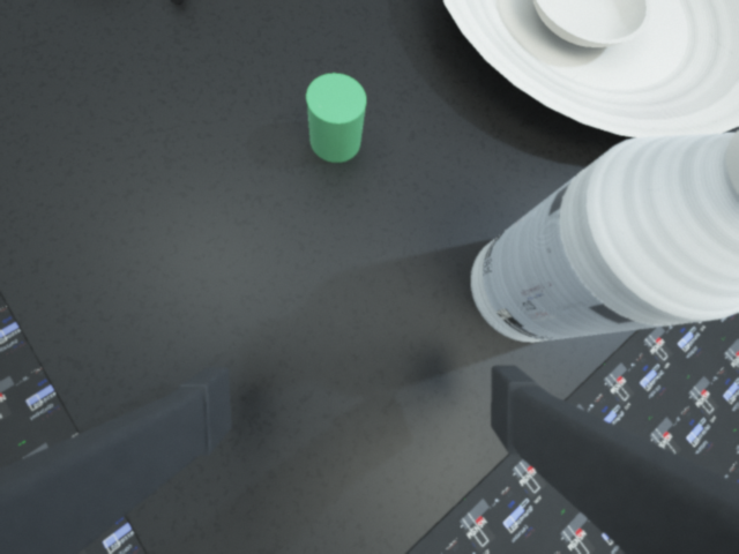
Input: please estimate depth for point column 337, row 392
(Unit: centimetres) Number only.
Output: 16.6
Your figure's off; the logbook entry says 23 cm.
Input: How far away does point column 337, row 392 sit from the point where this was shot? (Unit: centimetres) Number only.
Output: 23
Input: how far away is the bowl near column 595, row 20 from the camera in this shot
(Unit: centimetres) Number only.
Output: 32.9
